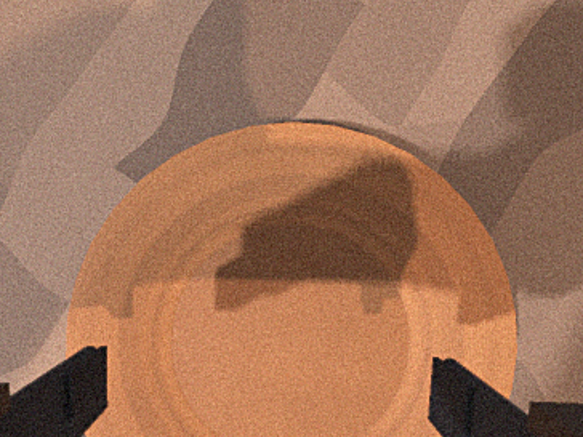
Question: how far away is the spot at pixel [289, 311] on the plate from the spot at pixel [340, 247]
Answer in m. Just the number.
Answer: 0.039

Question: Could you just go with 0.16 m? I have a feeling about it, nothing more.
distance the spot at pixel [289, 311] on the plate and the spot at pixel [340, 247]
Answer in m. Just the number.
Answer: 0.039

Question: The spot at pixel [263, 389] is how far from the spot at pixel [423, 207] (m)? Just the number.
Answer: 0.114

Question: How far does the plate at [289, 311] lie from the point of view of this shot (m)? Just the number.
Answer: 0.182

